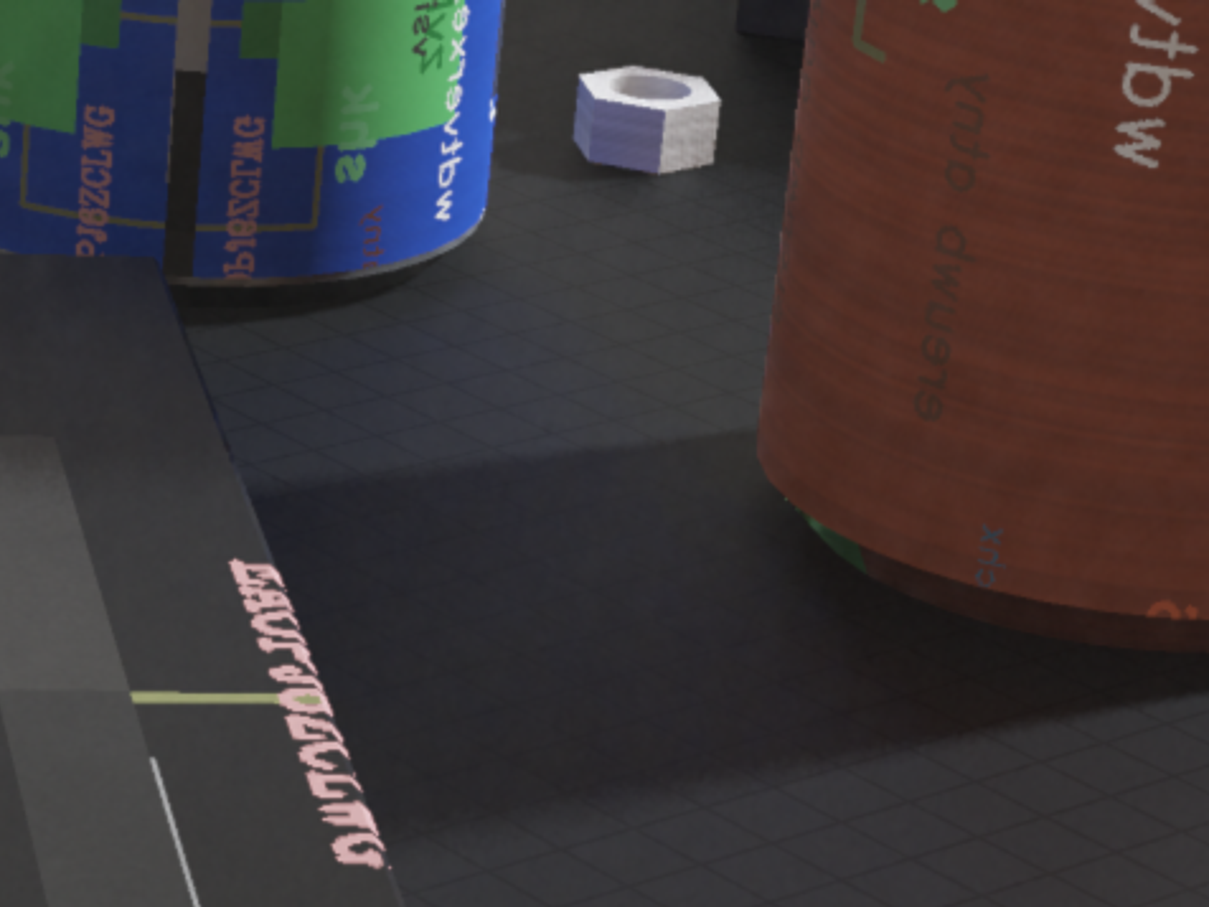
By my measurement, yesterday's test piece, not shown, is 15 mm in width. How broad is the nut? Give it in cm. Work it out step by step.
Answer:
Depth ≈ 63.2 cm
Endpoints: (578, 110), (713, 130)
Apparent size = √((713 − 578)² + (130 − 110)²) = 136 px
Focal length ≈ 5060 px
Real size = depth × apparent size / focal length = 63.2 × 136 / 5060 = 1.7 cm
